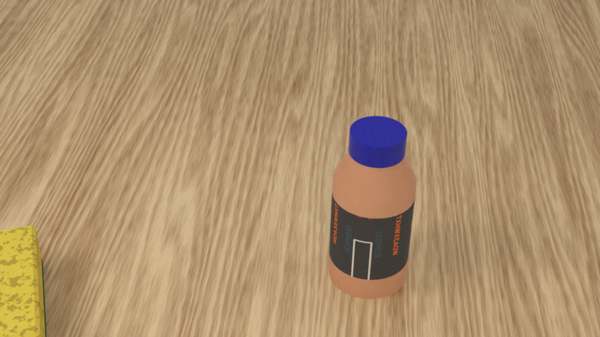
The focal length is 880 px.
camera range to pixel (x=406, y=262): 50.4cm.
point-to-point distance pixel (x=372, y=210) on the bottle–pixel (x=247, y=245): 10.4cm.
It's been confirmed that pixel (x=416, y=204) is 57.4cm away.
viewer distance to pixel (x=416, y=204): 57.4cm.
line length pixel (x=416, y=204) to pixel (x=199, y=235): 14.2cm.
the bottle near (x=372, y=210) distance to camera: 46.5cm.
